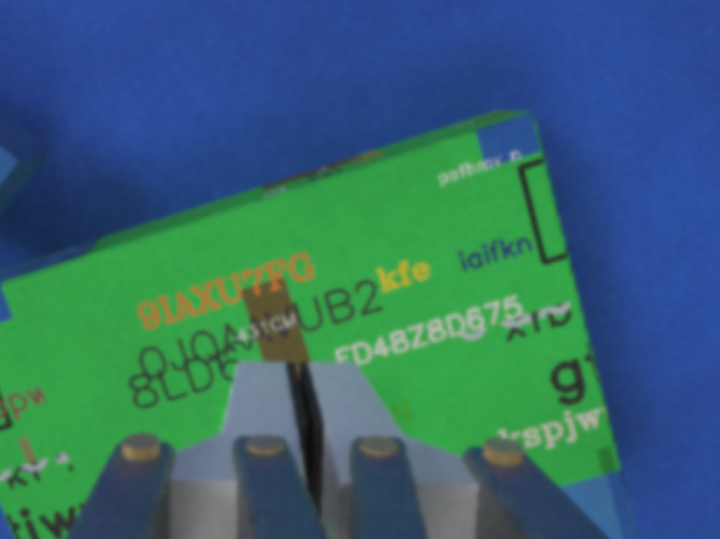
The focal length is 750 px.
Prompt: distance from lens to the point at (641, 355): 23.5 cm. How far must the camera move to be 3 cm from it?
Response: 20.5 cm

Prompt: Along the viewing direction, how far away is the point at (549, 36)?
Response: Approx. 21 cm

